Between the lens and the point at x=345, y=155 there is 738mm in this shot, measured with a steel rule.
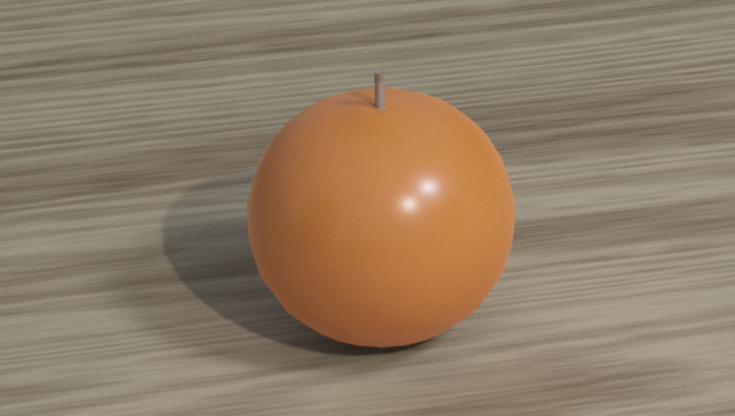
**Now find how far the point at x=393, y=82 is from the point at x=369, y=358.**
184mm

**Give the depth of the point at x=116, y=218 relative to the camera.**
846mm

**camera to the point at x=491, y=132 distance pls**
897mm

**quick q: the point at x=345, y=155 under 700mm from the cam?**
no

